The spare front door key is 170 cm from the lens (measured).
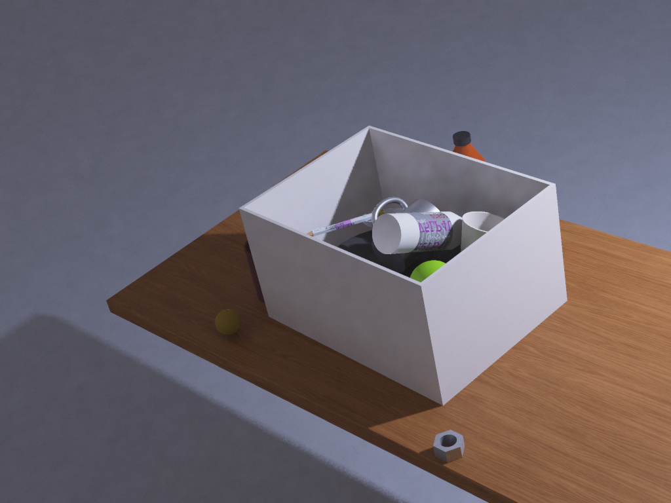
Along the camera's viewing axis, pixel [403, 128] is 383 cm out.
